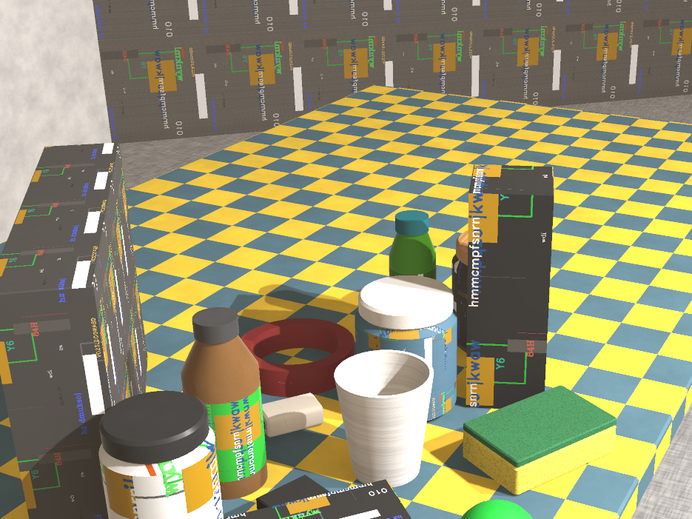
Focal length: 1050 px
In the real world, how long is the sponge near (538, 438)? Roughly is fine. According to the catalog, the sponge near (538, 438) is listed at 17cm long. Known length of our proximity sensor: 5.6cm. 17cm
